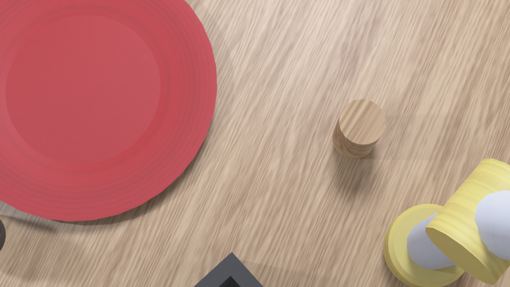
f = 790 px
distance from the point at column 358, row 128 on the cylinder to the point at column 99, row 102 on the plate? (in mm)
230 mm
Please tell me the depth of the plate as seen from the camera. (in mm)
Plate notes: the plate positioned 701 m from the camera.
It looks closer to 701 mm, so I'd double-check that 701 m.
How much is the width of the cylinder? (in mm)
36 mm
